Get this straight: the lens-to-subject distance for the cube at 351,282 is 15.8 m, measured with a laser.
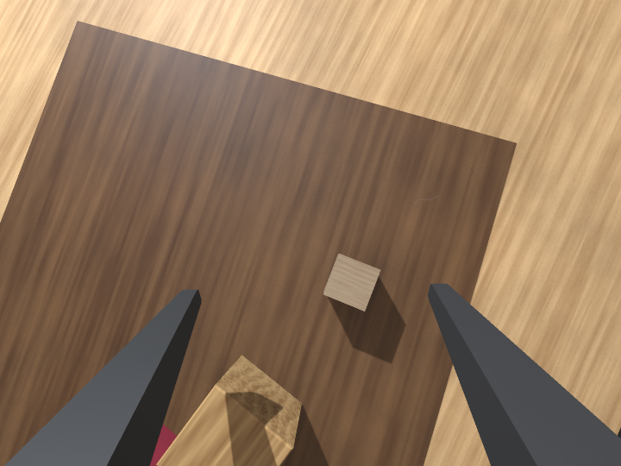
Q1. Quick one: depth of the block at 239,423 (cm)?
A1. 13.6 cm

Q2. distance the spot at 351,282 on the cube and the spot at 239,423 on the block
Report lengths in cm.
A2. 8.1 cm

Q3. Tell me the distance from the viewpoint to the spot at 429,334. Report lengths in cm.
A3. 17.6 cm

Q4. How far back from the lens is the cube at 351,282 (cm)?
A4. Roughly 15.8 cm. The 15.8 m figure must have the wrong number or unit.

